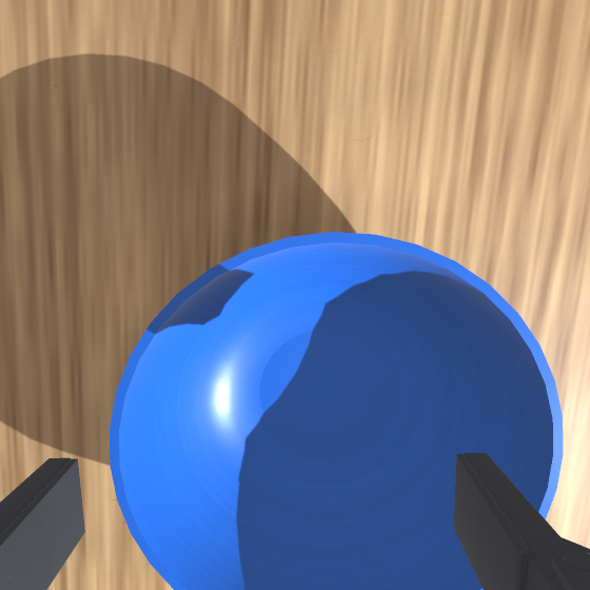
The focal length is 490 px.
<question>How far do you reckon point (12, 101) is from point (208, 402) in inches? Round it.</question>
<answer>About 5 inches.</answer>
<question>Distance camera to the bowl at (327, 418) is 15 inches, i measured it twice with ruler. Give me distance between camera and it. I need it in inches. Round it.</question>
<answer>That's given as 15 inches.</answer>
